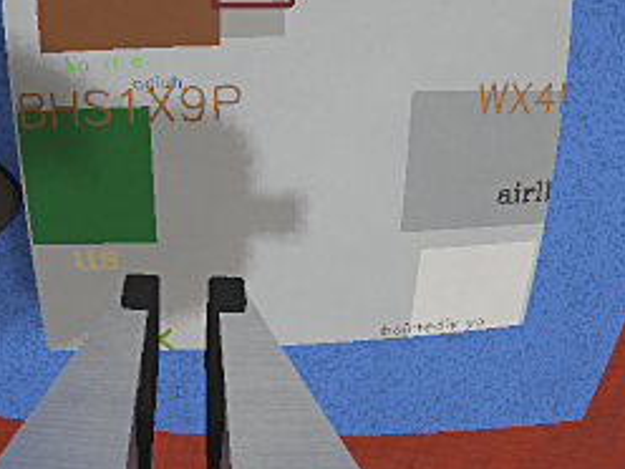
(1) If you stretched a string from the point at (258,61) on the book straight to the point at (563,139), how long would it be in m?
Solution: 0.119 metres.
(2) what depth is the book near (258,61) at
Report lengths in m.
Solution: 0.162 metres.
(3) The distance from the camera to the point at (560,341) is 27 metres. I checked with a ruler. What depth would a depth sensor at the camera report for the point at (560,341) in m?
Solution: Roughly 0.262 metres. The 27 metres figure must have the wrong number or unit.
